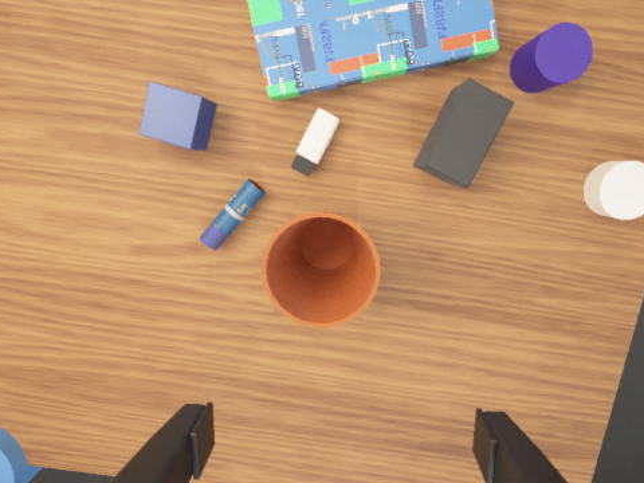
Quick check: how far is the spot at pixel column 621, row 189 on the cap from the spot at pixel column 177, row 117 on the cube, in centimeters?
Estimated: 34.9 cm.

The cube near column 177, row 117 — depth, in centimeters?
It's 32.8 cm away.

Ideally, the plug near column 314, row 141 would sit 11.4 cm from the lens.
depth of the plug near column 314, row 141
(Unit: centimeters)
I'd estimate 35 cm.

